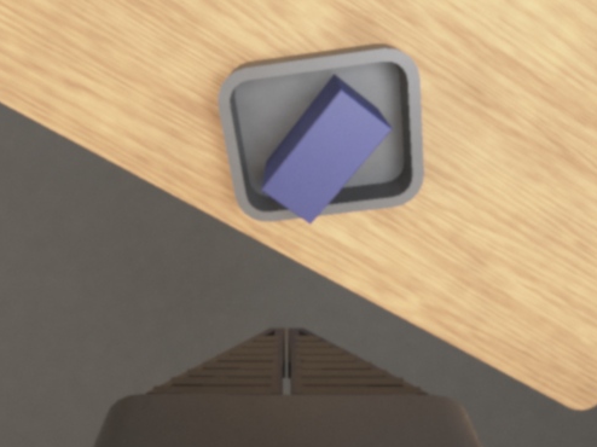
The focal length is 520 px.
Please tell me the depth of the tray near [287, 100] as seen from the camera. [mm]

~357 mm

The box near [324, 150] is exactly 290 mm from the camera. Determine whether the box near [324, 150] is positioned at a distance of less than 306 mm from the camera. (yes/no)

Yes

